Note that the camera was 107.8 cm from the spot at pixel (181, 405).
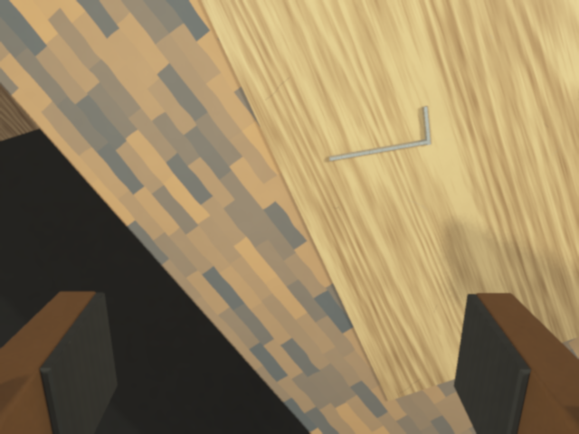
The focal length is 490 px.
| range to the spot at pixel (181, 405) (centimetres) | 107.8 |
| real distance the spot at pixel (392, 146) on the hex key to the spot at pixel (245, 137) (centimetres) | 13.1 |
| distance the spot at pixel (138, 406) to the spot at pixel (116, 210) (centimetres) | 63.5 |
